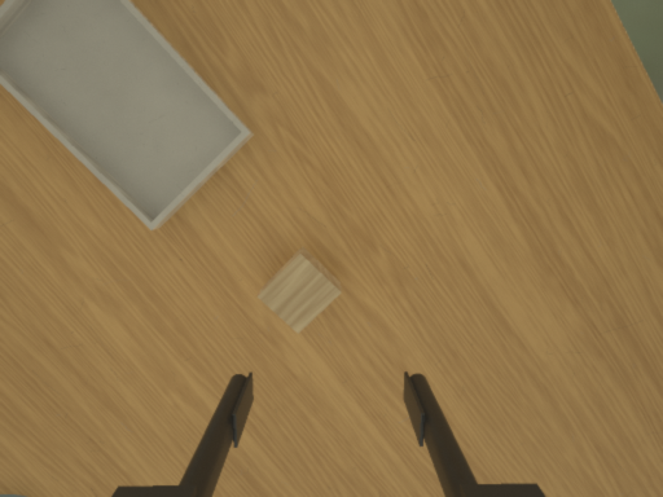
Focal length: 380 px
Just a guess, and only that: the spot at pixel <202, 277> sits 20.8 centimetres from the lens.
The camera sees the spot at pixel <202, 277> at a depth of 22.9 centimetres.
